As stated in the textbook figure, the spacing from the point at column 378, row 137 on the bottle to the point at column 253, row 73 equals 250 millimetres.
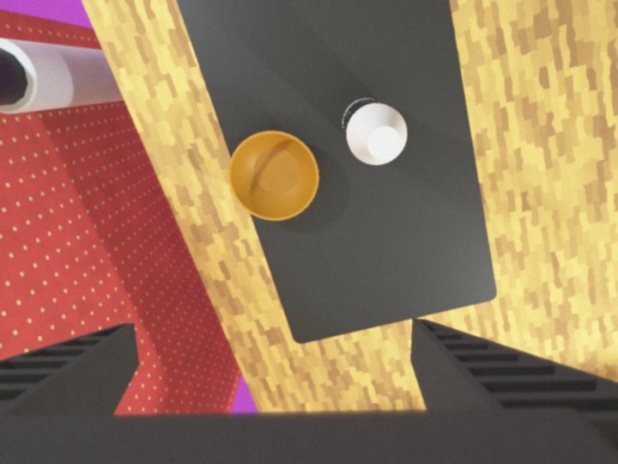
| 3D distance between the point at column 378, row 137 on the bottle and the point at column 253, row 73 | 250 millimetres |
